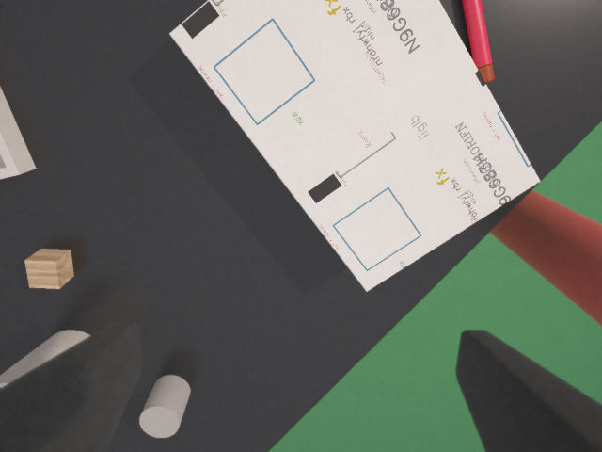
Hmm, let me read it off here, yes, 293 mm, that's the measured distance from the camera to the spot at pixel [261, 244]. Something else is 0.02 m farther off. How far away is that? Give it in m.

0.313 m

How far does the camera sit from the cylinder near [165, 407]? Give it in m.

approximately 0.297 m

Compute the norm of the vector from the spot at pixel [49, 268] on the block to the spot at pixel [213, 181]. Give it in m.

approximately 0.118 m

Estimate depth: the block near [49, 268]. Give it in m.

approximately 0.277 m

